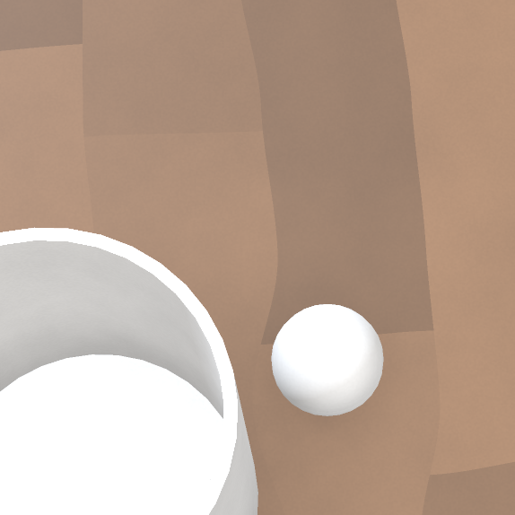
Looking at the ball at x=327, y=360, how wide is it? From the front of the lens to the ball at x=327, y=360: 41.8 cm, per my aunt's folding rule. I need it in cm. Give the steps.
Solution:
Depth ≈ 41.8 cm (given)
Edges: (288, 399), (366, 320)
Size in the image = √((366 - 288)² + (399 - 320)²) = 111 px
Focal length ≈ 1800 px
Real size = depth × size in the image / focal length = 41.8 × 111 / 1800 = 2.6 cm
